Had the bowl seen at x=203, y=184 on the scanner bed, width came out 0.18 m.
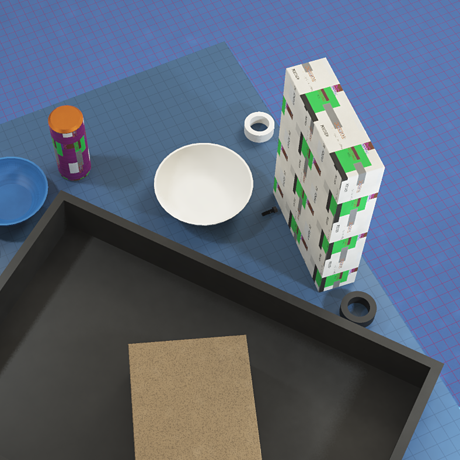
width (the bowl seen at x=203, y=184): 0.18 m
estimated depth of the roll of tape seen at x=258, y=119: 1.96 m
